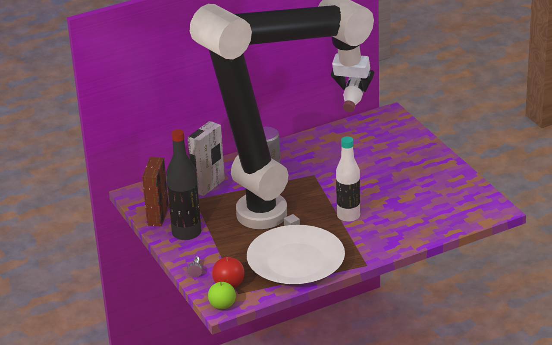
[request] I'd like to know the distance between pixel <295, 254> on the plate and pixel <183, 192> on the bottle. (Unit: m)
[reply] About 0.32 m.
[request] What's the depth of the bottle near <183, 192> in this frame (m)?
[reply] Close to 3.93 m.
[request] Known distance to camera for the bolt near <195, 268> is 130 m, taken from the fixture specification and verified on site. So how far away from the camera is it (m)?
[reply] I think there's been a mix-up: it looks like 3.86 m, not 130 m.
